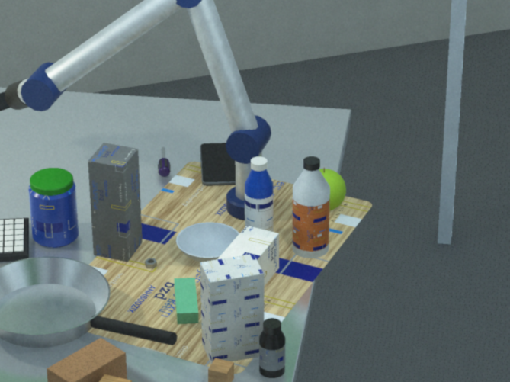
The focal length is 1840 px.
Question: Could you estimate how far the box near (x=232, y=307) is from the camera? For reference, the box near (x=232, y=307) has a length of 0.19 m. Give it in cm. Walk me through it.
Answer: True size ~ 19.0 cm (as stated)
Edge pixels: (231, 257), (234, 359)
Size in the image = sqrt((234 - 231)**2 + (359 - 257)**2) = 102 px
Distance from the camera = focal length * true size / size in the image = 1840 * 19.0 / 102 = 342.7 cm
